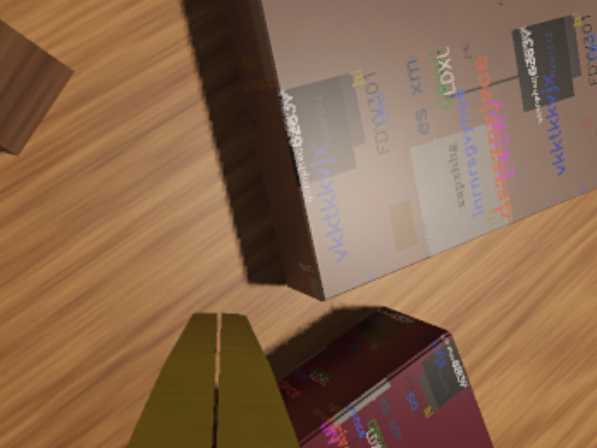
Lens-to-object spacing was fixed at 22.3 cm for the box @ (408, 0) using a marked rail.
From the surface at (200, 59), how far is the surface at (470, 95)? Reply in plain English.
9.6 cm
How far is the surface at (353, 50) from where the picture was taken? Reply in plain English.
21.5 cm.
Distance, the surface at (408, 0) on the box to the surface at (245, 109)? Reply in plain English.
It comes to 6.5 cm.
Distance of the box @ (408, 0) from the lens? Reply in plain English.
The depth is 22.3 cm.
